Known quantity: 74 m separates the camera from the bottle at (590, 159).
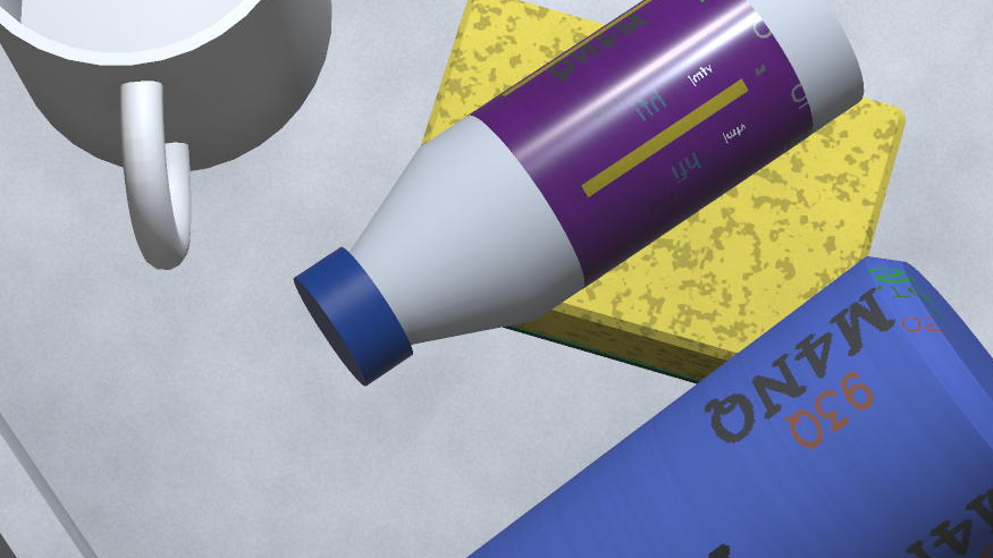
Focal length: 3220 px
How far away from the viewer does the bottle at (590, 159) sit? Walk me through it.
74 m can't be right, so I'll go by the picture.
Physical span ≈ 4.8 cm
Edges: (518, 83), (632, 254)
Span in the image = √((632 - 518)² + (254 - 83)²) = 206 px
Depth = focal length · physical span / span in the image = 3220 · 4.8 / 206 = 75.0 cm
